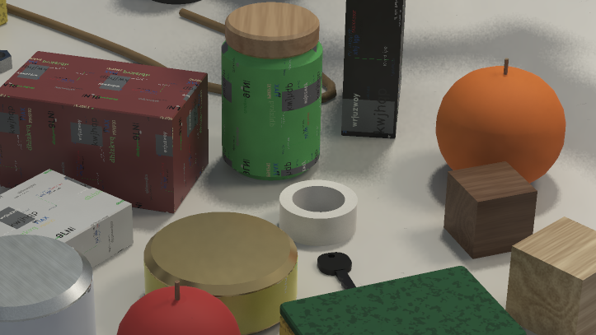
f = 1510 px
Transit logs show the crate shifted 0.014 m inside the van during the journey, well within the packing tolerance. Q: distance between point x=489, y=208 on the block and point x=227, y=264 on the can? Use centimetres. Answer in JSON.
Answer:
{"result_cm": 16.4}
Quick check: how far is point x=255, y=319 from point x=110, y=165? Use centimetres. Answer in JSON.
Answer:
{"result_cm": 17}
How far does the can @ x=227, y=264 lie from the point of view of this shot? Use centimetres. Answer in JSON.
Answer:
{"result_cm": 81.5}
